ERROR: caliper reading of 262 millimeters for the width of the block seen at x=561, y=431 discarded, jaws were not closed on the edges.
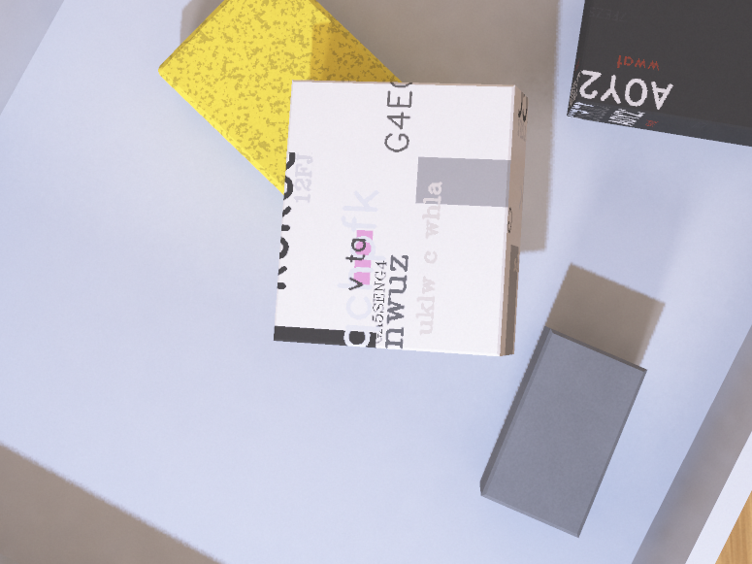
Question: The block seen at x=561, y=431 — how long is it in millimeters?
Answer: 61 millimeters

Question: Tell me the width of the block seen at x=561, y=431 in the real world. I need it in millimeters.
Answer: 38 millimeters

